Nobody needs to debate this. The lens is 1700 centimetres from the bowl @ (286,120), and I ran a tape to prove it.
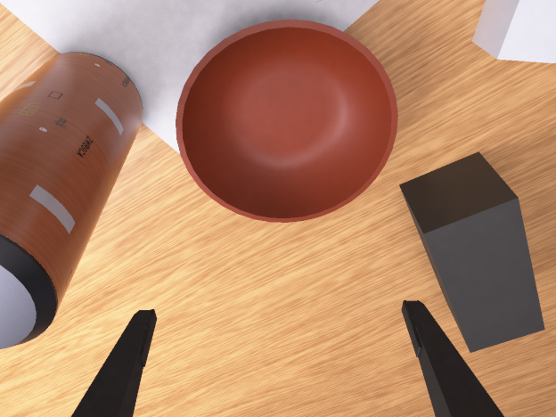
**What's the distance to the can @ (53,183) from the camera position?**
13.4 centimetres

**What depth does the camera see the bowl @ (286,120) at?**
Roughly 23.2 centimetres. The 1700 centimetres figure must have the wrong number or unit.

